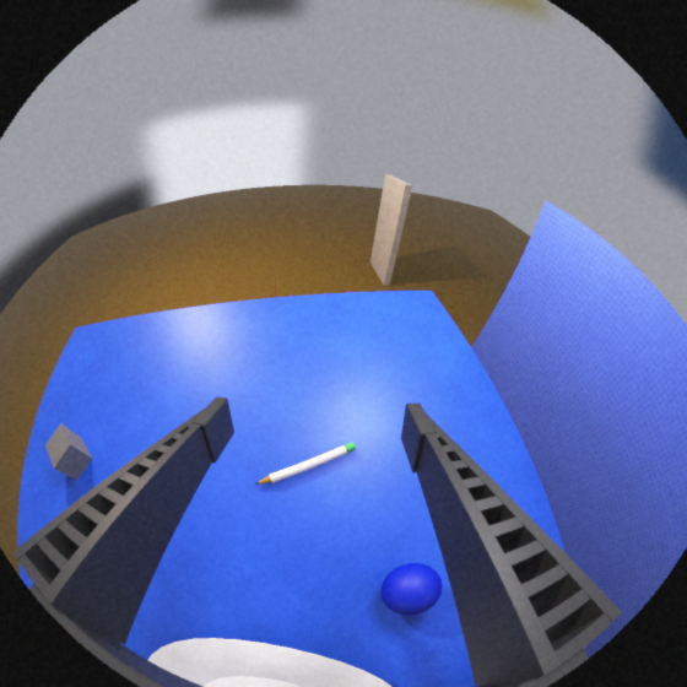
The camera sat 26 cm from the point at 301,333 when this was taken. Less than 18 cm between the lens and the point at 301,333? no
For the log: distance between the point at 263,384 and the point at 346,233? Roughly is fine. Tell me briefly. Taking depth into account, the point at 263,384 and the point at 346,233 are 188 cm apart.
